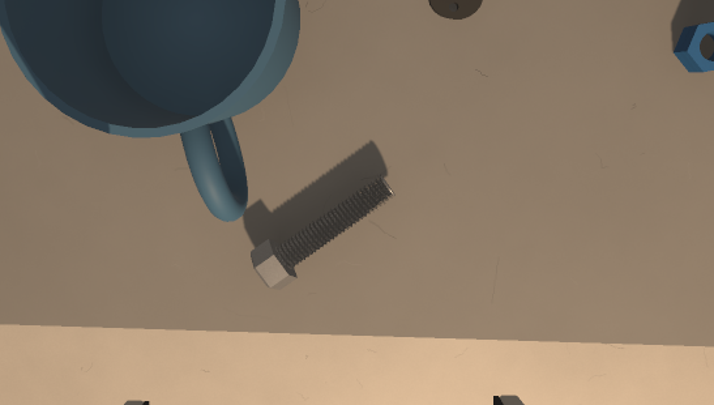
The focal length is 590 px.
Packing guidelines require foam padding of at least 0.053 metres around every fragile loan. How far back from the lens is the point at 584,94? About 0.259 metres
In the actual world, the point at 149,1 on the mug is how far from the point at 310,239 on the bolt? About 0.123 metres
